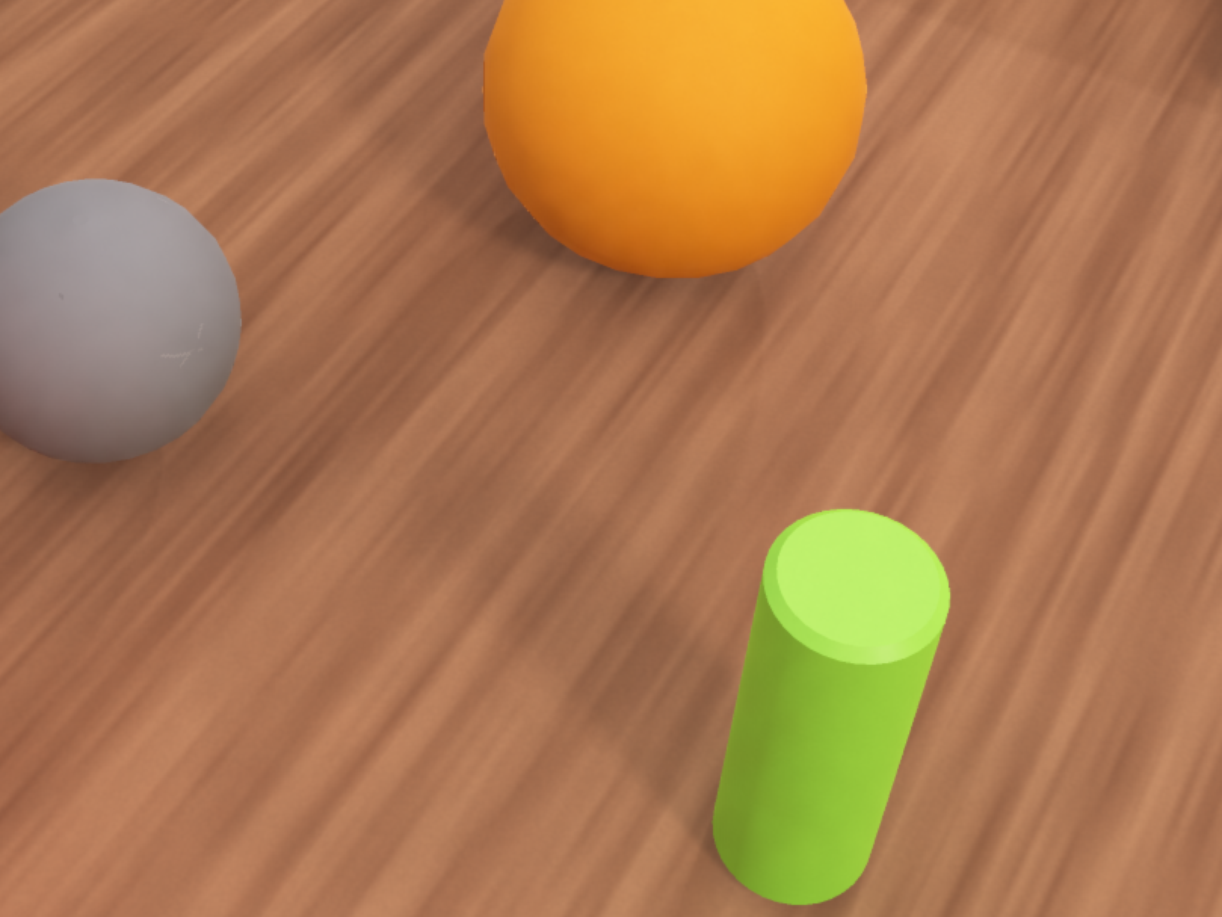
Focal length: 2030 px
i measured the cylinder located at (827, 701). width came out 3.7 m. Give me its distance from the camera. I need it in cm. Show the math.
3.7 m can't be right, so I'll go by the picture.
Actual span: about 2.0 cm
Opposite edges: (738, 689), (910, 724)
Span in pixels = sqrt((910 - 738)^2 + (724 - 689)^2) = 176 px
Depth = focal length * actual span / span in pixels = 2030 * 2.0 / 176 = 23.1 cm
